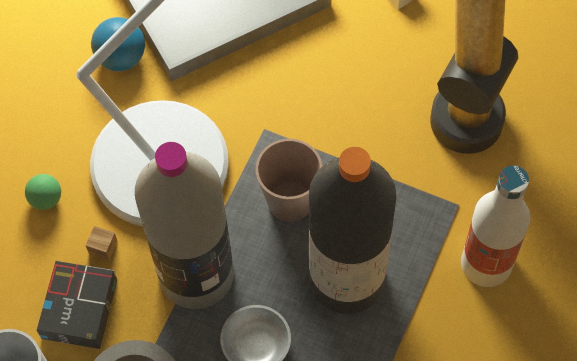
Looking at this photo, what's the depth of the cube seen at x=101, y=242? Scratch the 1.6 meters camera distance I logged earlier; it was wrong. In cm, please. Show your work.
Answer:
True size ≈ 3.2 cm
Endpoints: (88, 238), (114, 247)
Apparent size = √((114 − 88)² + (247 − 238)²) = 28 px
Focal length ≈ 1320 px
Distance from the camera = focal length × true size ÷ apparent size = 1320 × 3.2 ÷ 28 = 150.9 cm
